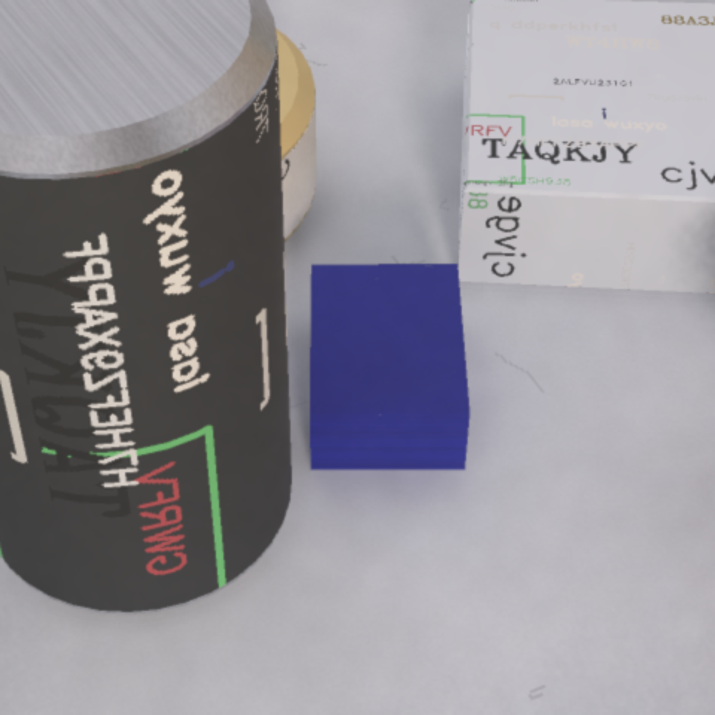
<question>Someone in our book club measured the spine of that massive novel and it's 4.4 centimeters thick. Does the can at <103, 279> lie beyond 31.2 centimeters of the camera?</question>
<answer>no</answer>
